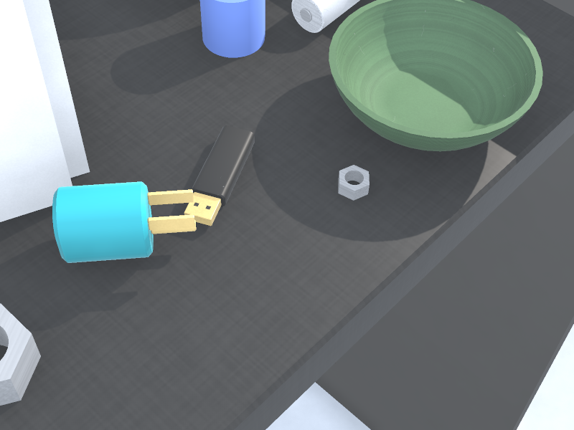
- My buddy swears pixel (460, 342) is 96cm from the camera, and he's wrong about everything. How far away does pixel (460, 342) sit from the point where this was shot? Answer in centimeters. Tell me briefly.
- 98.2 cm from the camera.
